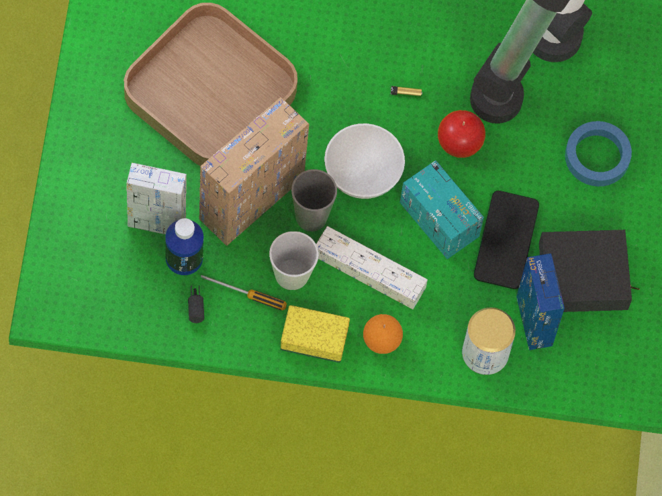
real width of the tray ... 0.24 m.
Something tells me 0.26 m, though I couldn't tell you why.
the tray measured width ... 0.24 m.
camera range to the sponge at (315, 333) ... 4.96 m.
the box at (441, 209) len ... 0.14 m.
